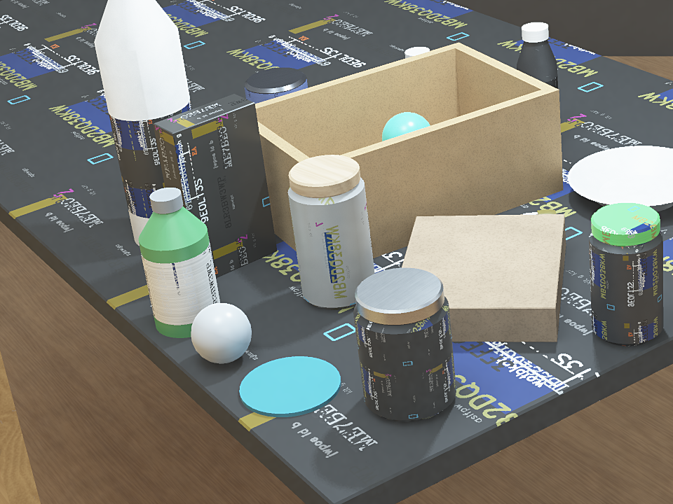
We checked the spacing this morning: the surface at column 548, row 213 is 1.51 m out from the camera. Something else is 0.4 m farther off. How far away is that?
1.91 m

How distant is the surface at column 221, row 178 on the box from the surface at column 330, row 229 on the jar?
about 0.16 m

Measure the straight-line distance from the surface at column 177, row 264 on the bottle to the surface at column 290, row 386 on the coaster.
about 0.17 m

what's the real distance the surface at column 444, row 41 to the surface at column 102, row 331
about 1.08 m

